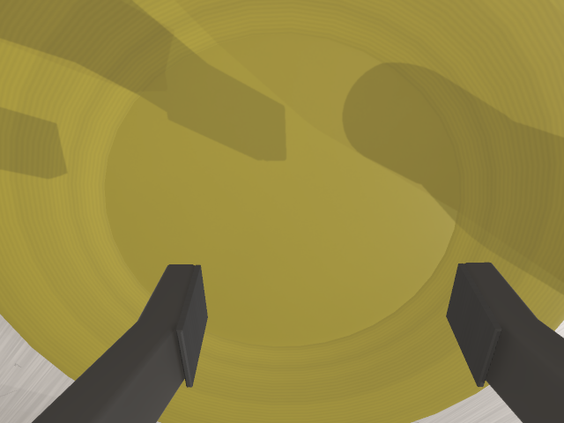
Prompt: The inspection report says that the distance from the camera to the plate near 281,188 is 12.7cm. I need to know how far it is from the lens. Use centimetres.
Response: The depth is 12.7cm.

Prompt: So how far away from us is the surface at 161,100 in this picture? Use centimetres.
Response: Depth: 11.5cm.

